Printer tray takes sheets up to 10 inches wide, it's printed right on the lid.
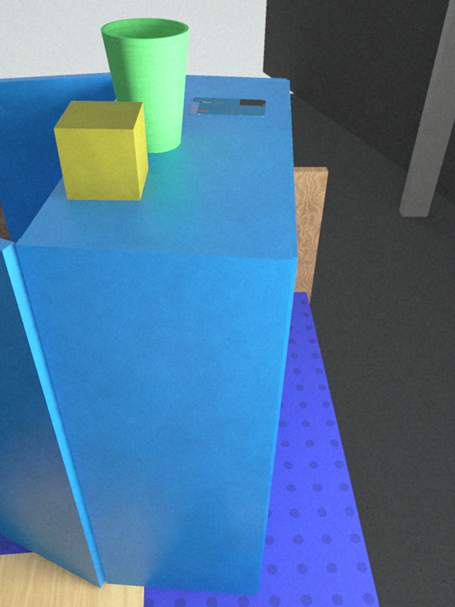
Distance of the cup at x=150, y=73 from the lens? 18.9 inches
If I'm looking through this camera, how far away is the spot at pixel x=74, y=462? 22.7 inches
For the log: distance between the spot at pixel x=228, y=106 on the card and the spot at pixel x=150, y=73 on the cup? 6.7 inches
